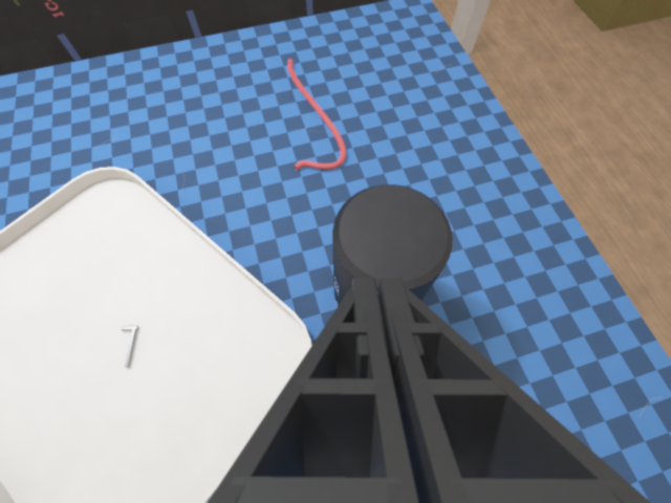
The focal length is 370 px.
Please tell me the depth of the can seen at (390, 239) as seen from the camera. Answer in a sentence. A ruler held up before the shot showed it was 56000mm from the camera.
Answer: Roughly 225mm. The 56000mm figure must have the wrong number or unit.
